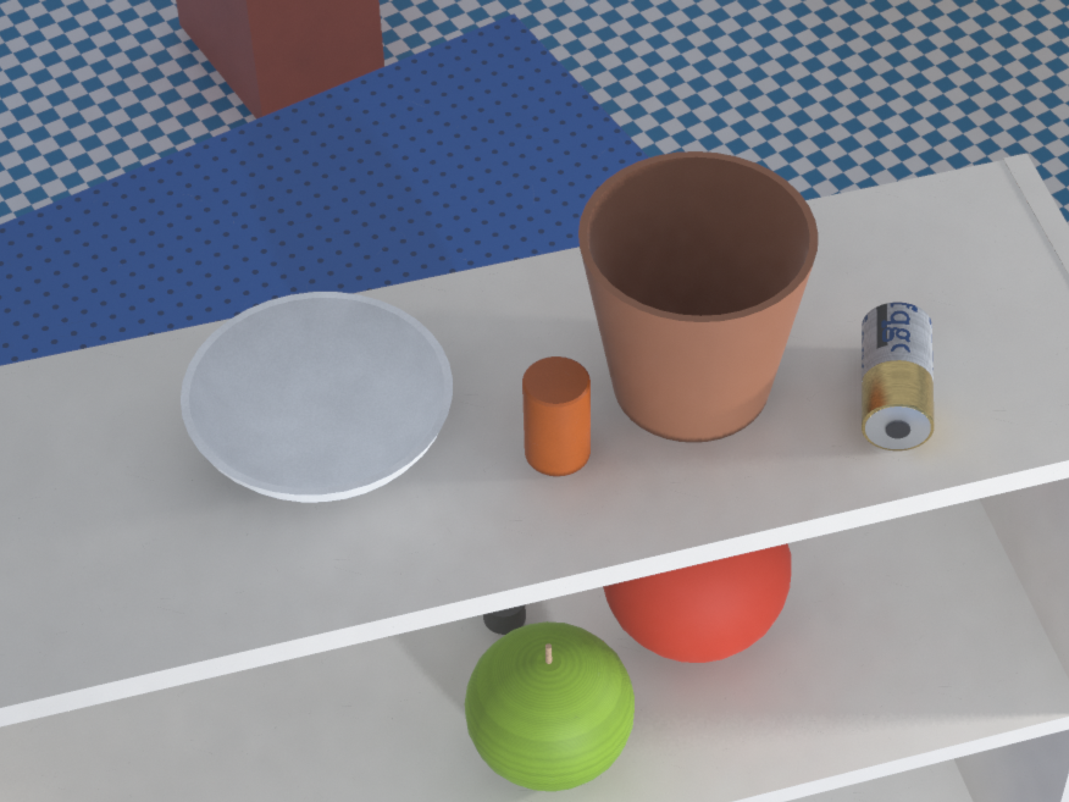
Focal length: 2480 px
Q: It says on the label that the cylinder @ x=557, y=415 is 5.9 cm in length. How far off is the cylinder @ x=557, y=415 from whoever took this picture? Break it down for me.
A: Actual size ~ 5.9 cm, as given
Opposite edges: (556, 357), (556, 475)
Size in pixels = 475 - 357 = 118 px
Distance = focal length * actual size / size in pixels = 2480 * 5.9 / 118 = 124.0 cm
